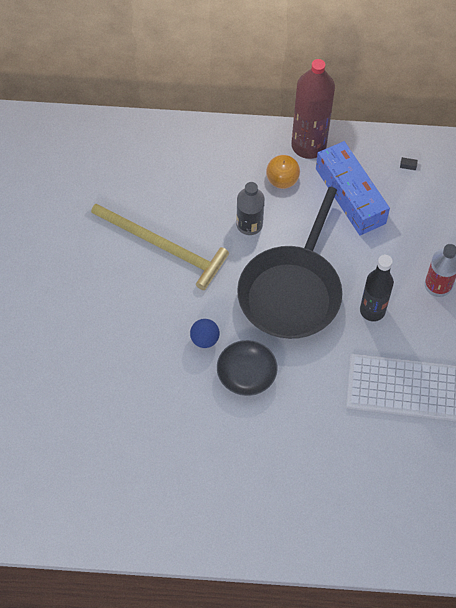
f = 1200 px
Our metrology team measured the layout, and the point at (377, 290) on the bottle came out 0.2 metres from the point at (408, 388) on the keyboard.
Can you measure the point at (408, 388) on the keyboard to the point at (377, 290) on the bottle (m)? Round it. According to the information above, 0.2 metres.
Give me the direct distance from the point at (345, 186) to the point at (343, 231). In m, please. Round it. Straight line: 0.1 metres.
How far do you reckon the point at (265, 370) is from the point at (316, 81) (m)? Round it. It comes to 0.6 metres.
